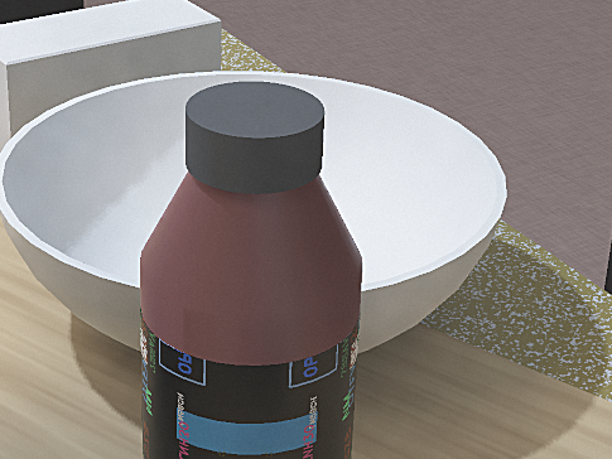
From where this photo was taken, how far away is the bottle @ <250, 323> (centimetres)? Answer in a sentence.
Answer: The z-distance from the camera to the bottle @ <250, 323> is 32.1 cm.
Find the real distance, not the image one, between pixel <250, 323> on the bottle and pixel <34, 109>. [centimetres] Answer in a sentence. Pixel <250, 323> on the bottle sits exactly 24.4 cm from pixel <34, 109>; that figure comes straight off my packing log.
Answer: As the crow flies, pixel <250, 323> on the bottle to pixel <34, 109> is 24.4 cm.
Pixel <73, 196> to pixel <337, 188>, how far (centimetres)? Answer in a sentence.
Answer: Going straight from pixel <73, 196> to pixel <337, 188> covers 9.1 cm.
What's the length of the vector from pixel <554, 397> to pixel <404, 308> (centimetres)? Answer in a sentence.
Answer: The Euclidean distance from pixel <554, 397> to pixel <404, 308> measures 6.3 cm.
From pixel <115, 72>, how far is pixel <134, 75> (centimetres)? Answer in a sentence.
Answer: Measured point to point, pixel <115, 72> and pixel <134, 75> are 0.8 cm apart.
